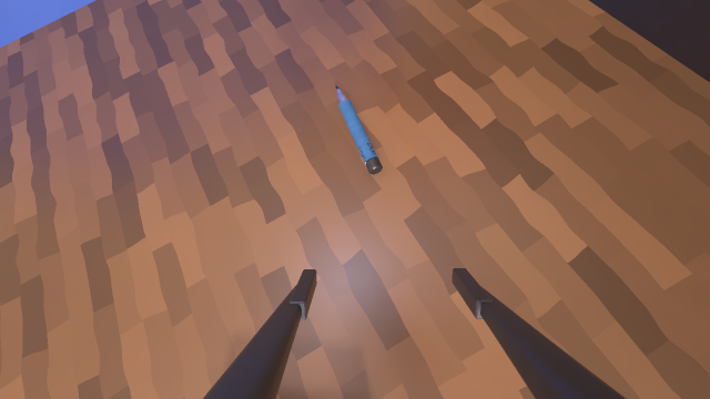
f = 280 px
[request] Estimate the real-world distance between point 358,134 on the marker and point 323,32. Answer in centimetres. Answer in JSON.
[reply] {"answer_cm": 14.6}
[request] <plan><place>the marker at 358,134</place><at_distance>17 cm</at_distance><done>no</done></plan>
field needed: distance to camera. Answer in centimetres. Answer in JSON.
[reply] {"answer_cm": 23.9}
